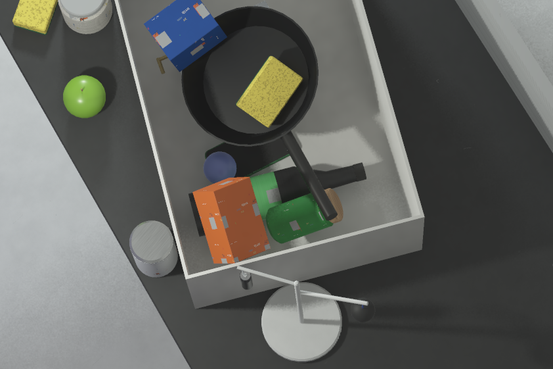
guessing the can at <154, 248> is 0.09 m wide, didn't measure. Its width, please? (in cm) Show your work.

Depth ≈ 406.3 cm
Edge pixels: (133, 255), (174, 242)
Size in the image = √((174 - 133)² + (255 - 242)²) = 43 px
Focal length ≈ 2430 px
Physical size = depth · size in the image / focal length = 406.3 · 43 / 2430 = 7.2 cm
